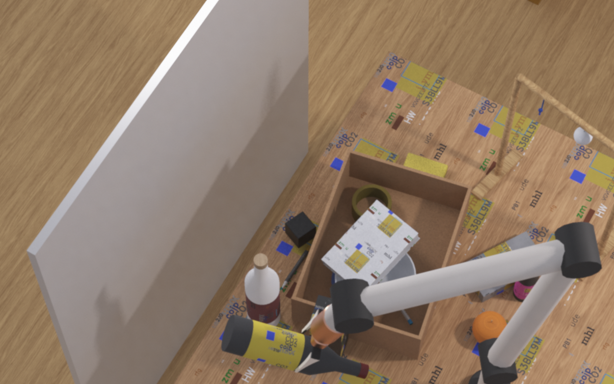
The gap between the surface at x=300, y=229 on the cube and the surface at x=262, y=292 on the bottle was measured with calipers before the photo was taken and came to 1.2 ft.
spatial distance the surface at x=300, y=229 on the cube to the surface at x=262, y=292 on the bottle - 1.2 ft
